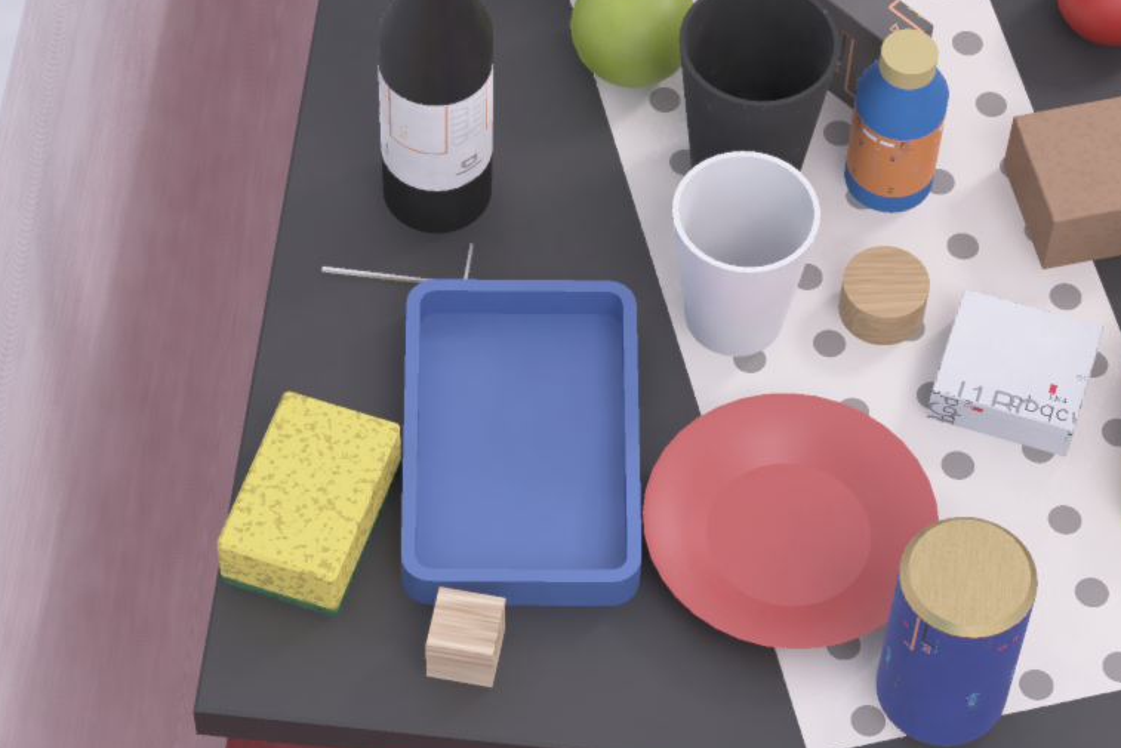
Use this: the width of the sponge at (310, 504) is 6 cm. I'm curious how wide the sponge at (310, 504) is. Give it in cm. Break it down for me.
Real size ≈ 6.0 cm, as given
No estimate is needed, so the answer is 6.0 cm.
